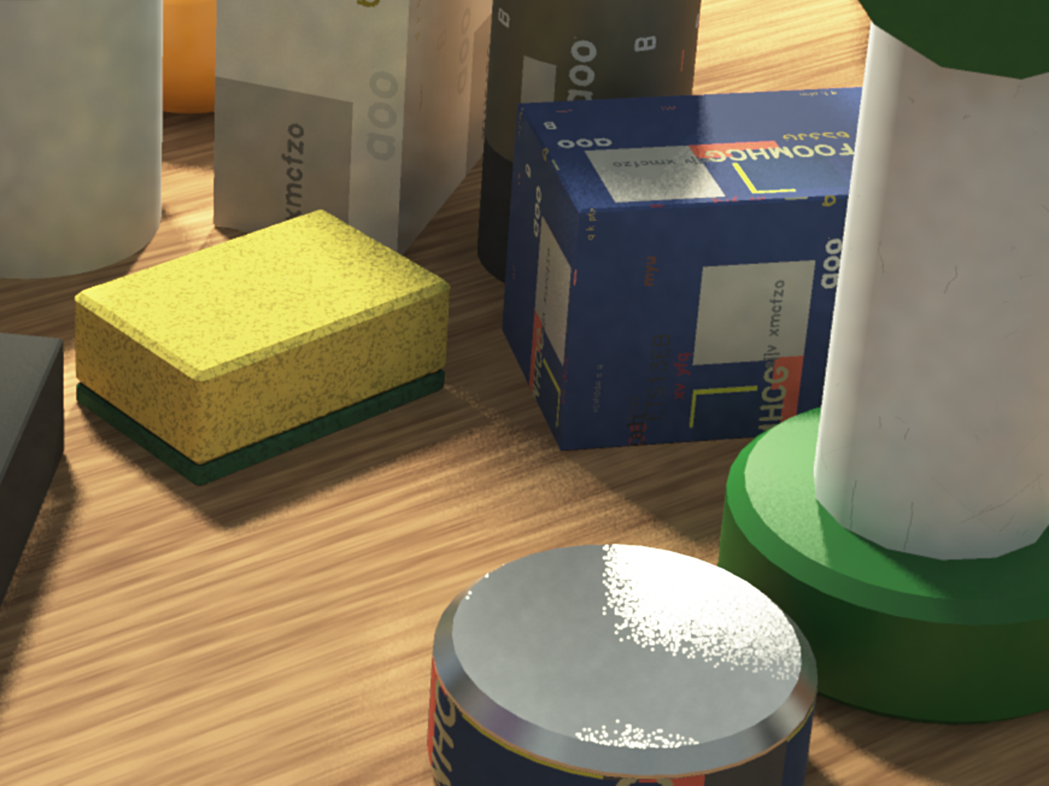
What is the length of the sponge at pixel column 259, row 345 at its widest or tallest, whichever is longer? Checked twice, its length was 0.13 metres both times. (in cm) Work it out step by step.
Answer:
Actual size = 13.0 cm (given)
No estimate is needed, so the answer is 13.0 cm.
